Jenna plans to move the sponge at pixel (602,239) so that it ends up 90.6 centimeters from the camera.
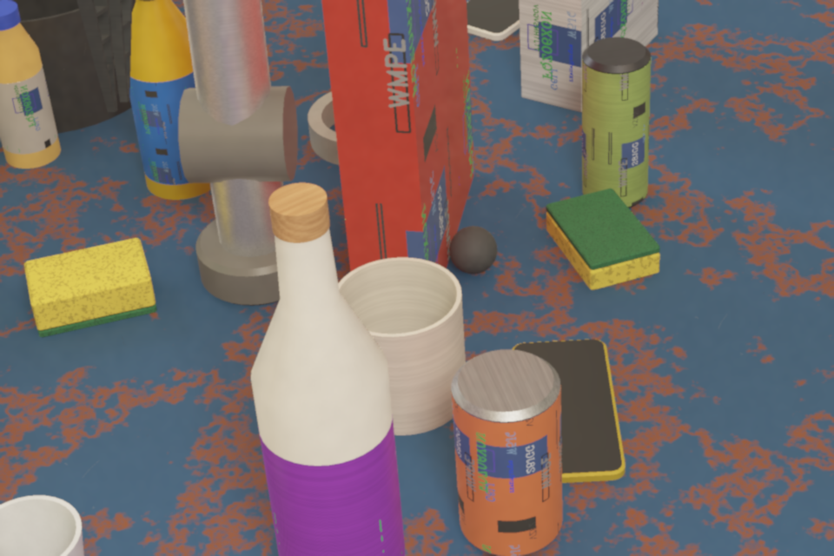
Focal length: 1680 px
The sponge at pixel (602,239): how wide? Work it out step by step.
Distance from the camera ≈ 129.9 cm
Opposite edges: (571, 261), (634, 215)
Span in the image = √((634 - 571)² + (261 - 215)²) = 78 px
Physical span = distance from the camera · span in the image / focal length = 129.9 · 78 / 1680 = 6.0 cm
